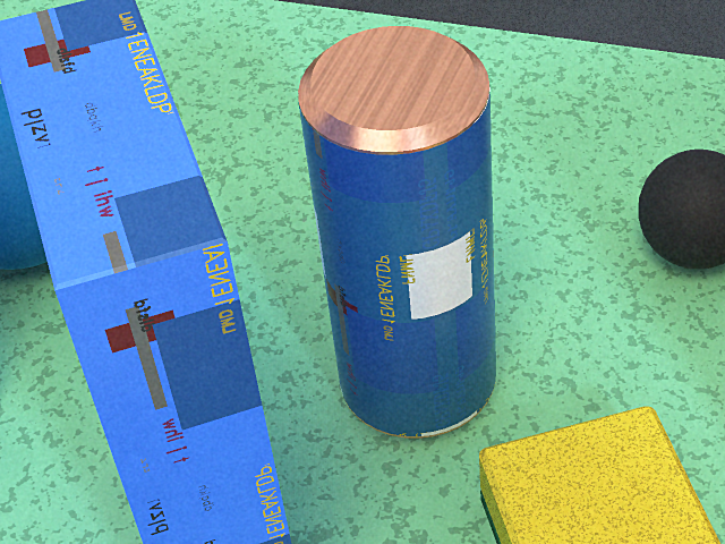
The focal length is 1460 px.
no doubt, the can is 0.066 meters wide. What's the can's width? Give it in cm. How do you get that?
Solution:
True size ≈ 6.6 cm (your figure)
There's nothing to calculate: the width is 6.6 cm.
